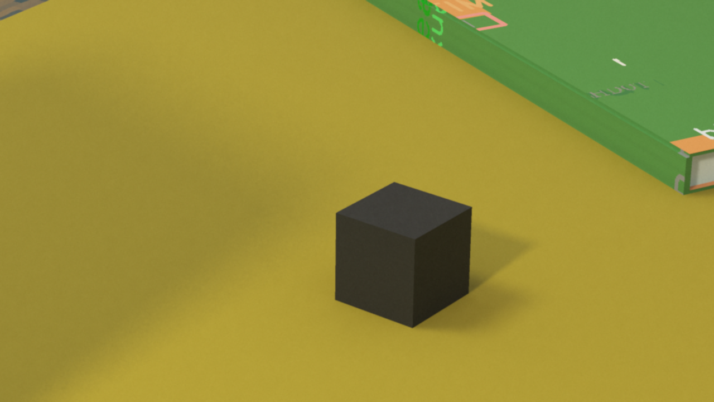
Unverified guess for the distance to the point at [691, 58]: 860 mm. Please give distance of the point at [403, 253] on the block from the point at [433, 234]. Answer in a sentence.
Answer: The segment joining the point at [403, 253] on the block and the point at [433, 234] has a length of 9 mm.
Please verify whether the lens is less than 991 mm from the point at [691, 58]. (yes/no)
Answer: Yes.
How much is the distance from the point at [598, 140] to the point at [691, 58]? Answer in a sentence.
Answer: Measured point to point, the point at [598, 140] and the point at [691, 58] are 49 mm apart.
